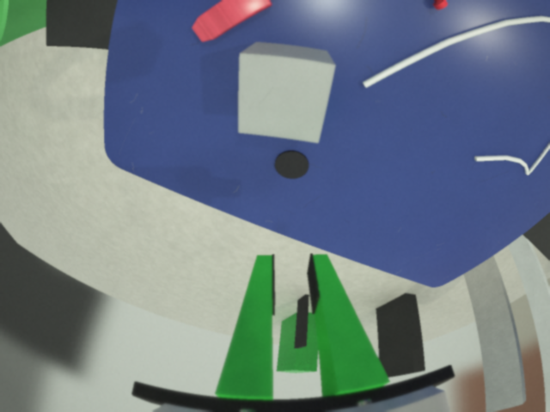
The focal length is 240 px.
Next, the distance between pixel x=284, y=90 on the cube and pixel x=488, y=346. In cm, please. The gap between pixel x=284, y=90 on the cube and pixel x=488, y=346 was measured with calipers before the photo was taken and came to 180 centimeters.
180 centimeters.
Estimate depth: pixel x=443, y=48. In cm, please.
~9.1 centimeters.
